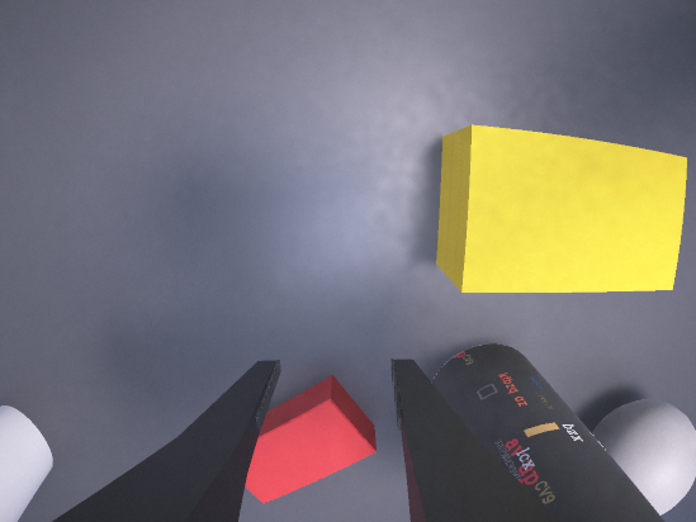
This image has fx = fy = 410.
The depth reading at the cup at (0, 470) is 14.9 centimeters.
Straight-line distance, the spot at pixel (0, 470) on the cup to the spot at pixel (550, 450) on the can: 26.9 centimeters.
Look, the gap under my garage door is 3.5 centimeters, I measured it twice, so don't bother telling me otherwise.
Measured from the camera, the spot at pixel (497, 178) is 11.8 centimeters away.
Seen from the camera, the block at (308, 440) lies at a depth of 16.3 centimeters.
